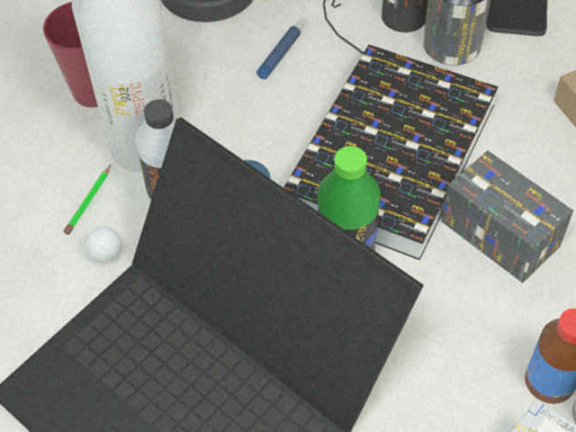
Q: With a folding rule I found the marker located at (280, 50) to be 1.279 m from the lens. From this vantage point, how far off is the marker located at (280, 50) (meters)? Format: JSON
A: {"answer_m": 1.279}
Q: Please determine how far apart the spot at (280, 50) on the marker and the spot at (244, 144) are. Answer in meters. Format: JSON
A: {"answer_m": 0.145}
